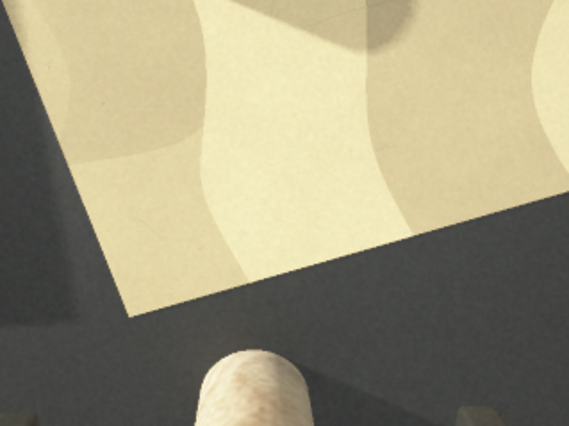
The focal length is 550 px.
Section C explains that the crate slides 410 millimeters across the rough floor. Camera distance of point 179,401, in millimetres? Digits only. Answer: 220
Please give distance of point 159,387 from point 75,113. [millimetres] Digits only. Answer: 113
